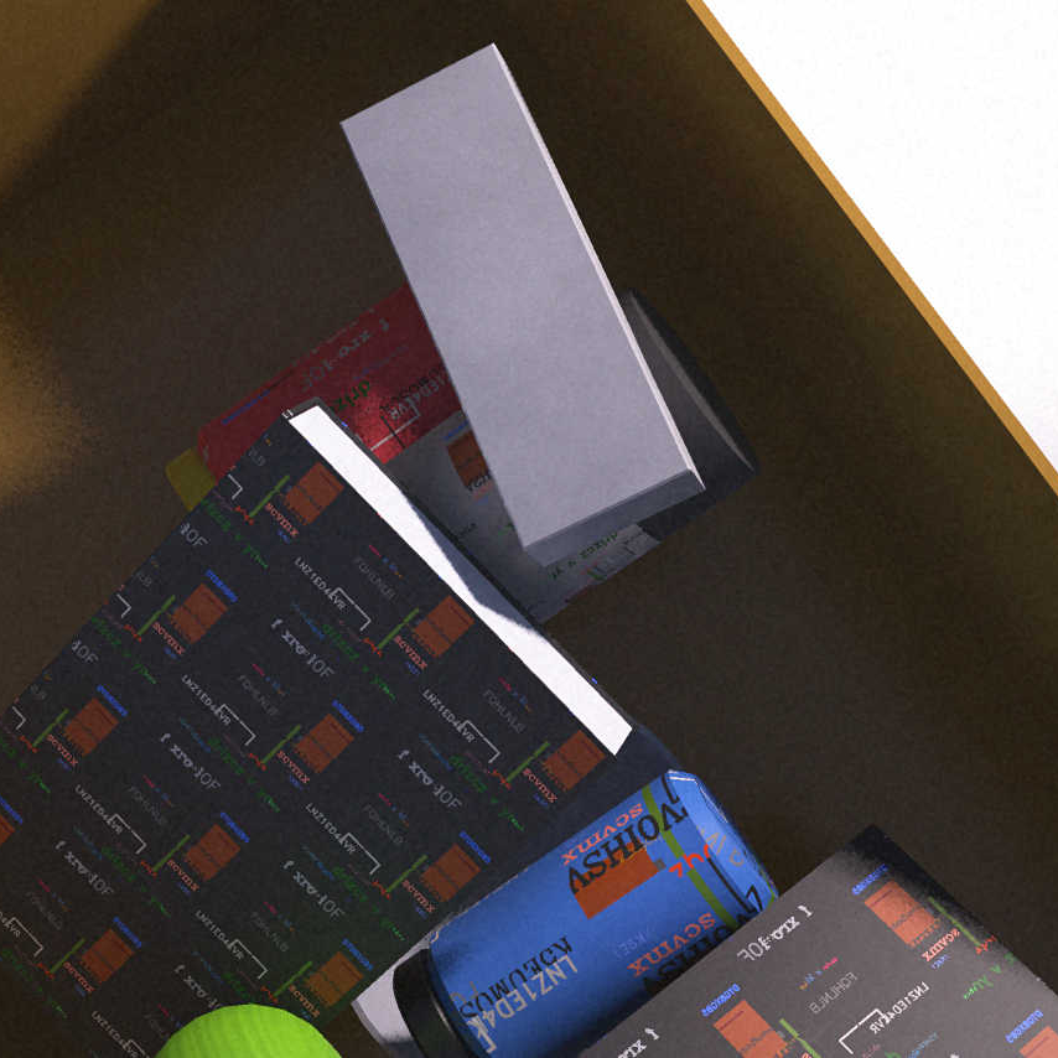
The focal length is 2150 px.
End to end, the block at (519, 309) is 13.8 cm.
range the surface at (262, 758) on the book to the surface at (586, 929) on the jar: 11 cm
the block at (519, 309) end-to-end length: 13.8 cm
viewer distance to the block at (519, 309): 57.7 cm
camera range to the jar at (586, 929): 62.3 cm
